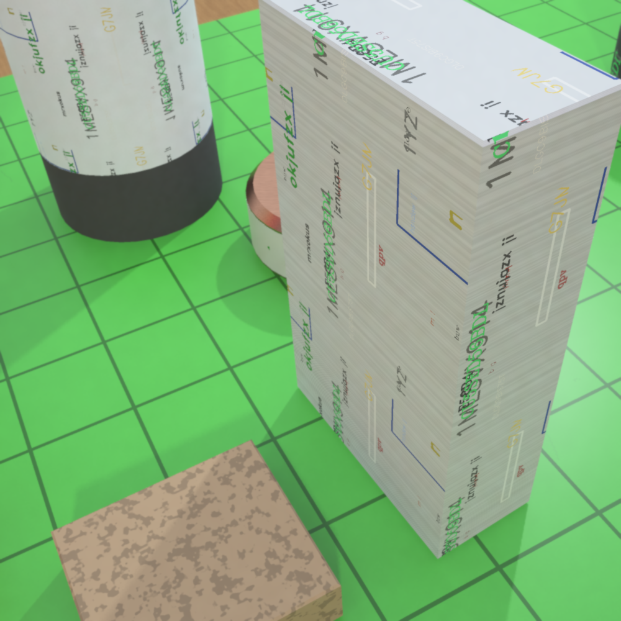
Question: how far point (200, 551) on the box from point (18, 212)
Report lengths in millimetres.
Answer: Approx. 245 millimeters

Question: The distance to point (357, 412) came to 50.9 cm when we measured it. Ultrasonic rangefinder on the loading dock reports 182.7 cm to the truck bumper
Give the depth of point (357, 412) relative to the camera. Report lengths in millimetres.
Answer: 509 millimeters

